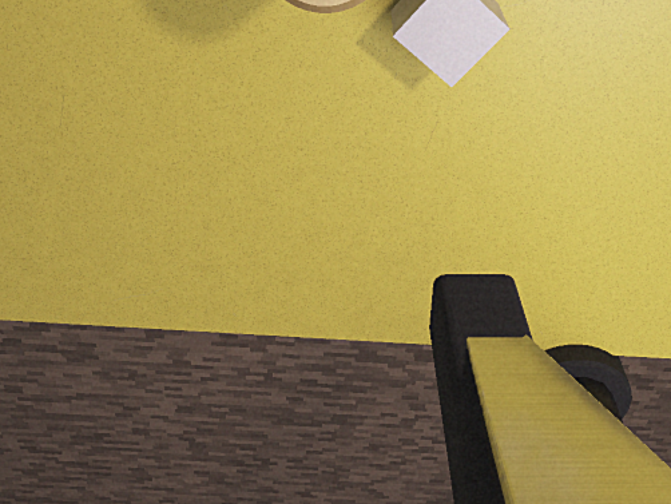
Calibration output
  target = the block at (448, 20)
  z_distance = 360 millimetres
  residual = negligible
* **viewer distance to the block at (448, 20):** 360 millimetres
